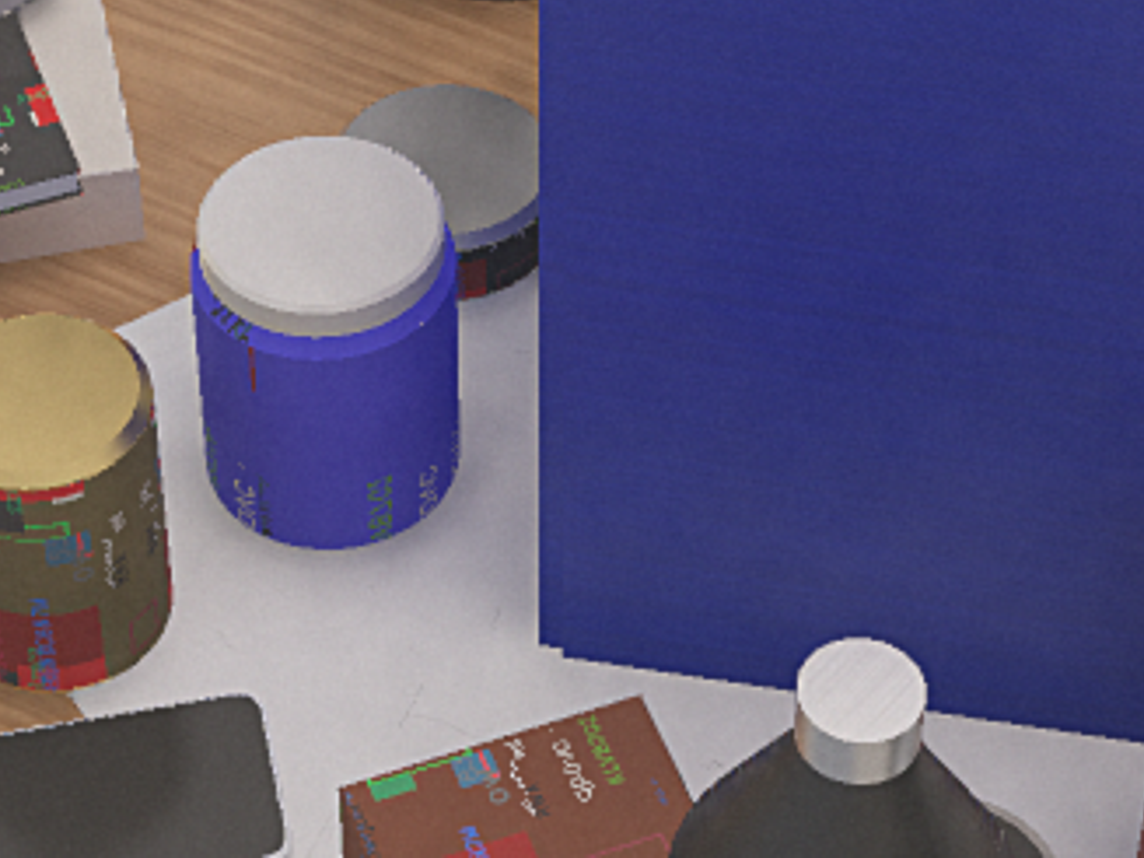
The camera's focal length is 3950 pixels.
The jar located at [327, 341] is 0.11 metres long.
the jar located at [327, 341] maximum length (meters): 0.11
